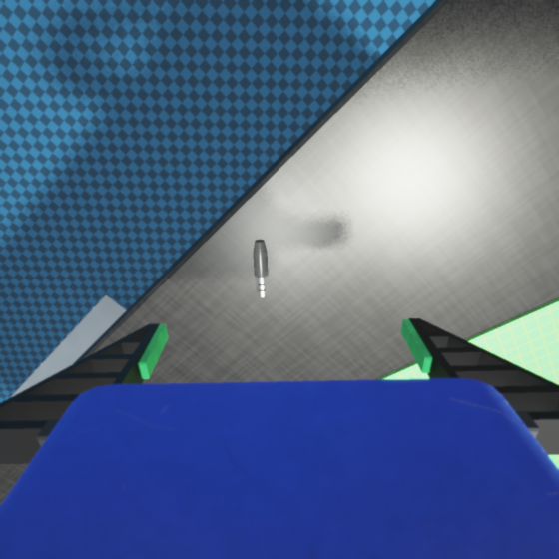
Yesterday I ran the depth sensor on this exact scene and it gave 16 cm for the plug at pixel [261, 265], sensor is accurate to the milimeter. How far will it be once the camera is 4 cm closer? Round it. Going by the figure you gave, it's 12 cm.
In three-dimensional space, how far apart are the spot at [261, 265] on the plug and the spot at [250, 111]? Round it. It comes to 74 cm.
